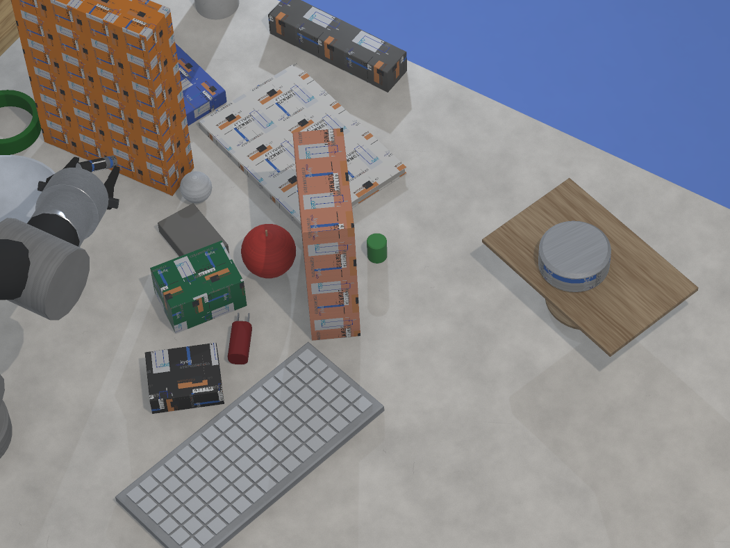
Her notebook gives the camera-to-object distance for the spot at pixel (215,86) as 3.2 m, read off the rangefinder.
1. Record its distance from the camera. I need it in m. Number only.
3.2
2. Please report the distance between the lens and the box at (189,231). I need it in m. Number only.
3.04
